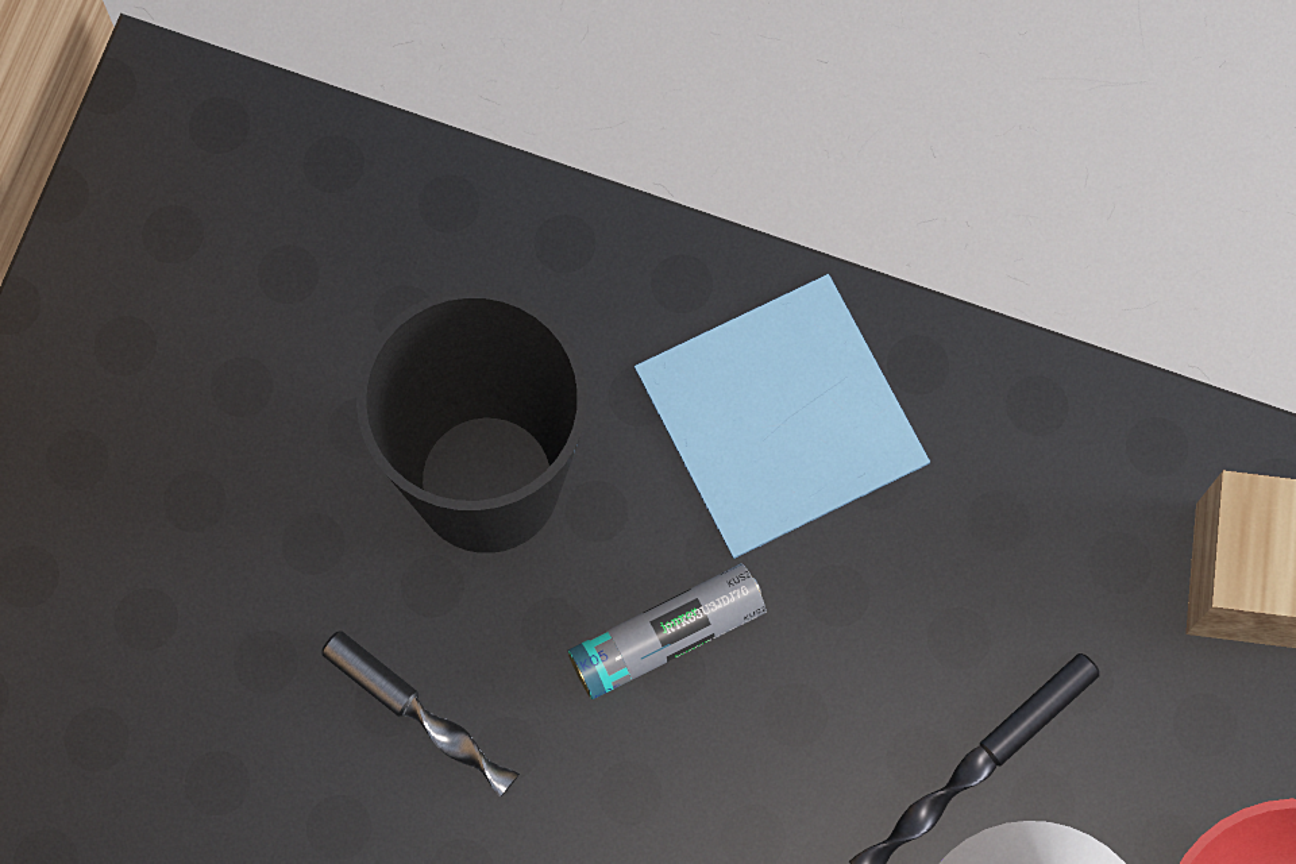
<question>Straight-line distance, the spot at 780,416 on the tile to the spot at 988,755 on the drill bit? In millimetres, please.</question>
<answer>134 mm.</answer>
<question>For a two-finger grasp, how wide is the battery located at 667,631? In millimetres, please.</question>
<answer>17 mm.</answer>
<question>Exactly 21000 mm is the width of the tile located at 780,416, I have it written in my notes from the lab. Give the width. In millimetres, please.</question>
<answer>That 21000 mm doesn't fit this picture. I'd estimate 74 mm.</answer>
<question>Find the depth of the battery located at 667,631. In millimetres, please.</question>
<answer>946 mm.</answer>
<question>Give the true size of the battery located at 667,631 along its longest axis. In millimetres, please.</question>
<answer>66 mm.</answer>
